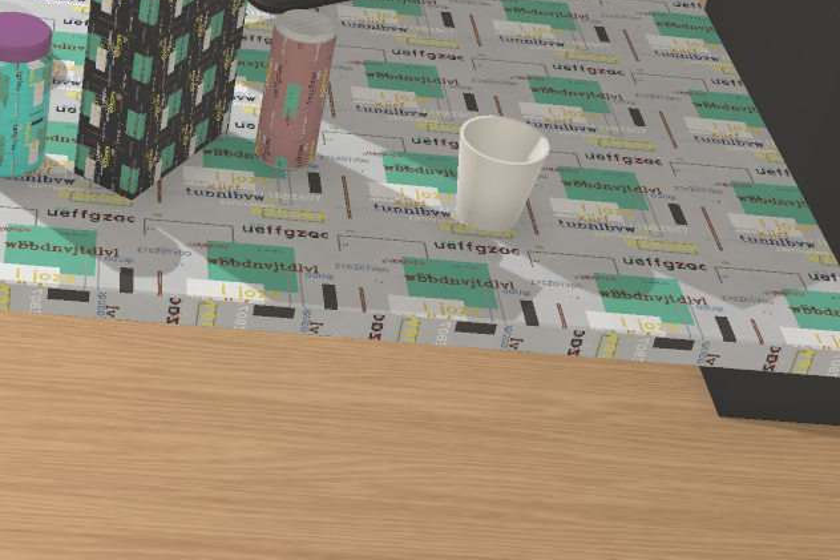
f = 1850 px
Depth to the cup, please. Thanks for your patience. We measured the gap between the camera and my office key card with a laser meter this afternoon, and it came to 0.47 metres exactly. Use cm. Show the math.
Actual size ≈ 6.4 cm
Edge pixels: (459, 171), (537, 175)
Apparent size = sqrt((537 - 459)^2 + (175 - 171)^2) = 78 px
Depth = focal length * actual size / apparent size = 1850 * 6.4 / 78 = 151.8 cm
